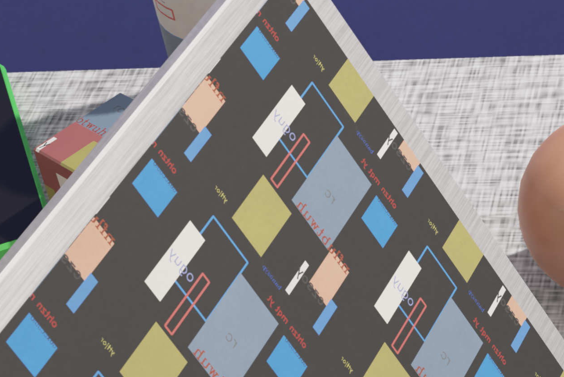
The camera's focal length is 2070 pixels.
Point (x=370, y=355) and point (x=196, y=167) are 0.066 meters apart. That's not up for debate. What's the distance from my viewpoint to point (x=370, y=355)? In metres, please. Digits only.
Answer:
0.493
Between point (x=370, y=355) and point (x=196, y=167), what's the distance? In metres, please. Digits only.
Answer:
0.066
